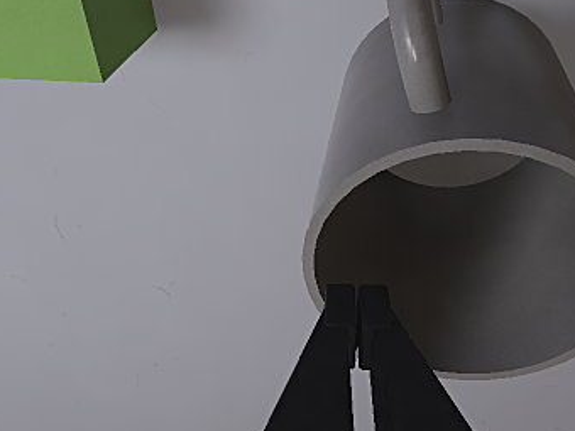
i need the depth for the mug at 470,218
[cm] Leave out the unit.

21.6

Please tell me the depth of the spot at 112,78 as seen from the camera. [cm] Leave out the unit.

23.7

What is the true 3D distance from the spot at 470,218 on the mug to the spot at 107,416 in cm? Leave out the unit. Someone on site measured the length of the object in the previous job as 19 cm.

31.3

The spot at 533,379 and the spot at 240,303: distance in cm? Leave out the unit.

16.3

